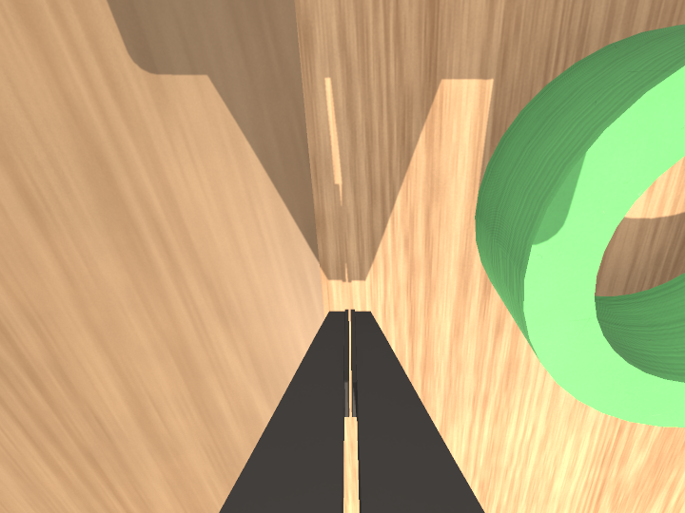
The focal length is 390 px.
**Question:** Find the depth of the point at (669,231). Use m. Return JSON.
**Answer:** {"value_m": 0.142}

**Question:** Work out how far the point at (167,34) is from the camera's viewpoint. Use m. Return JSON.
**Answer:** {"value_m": 0.122}

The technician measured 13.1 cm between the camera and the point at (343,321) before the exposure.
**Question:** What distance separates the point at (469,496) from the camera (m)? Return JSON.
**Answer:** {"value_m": 0.072}

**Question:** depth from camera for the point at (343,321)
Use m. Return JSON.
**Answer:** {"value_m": 0.131}

